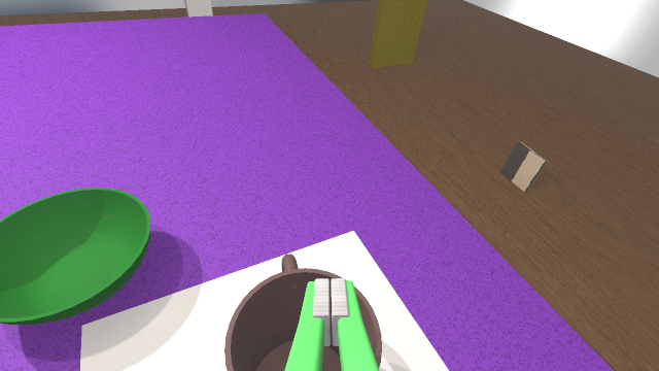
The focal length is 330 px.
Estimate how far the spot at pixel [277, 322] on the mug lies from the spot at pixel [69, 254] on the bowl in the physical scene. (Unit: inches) 9.2
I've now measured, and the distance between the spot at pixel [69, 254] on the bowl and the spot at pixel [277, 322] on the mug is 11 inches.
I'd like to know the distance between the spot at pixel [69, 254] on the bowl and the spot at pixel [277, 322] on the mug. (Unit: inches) 11
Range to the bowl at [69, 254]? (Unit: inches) 15.2
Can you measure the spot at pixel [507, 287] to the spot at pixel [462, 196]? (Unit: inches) 73.5
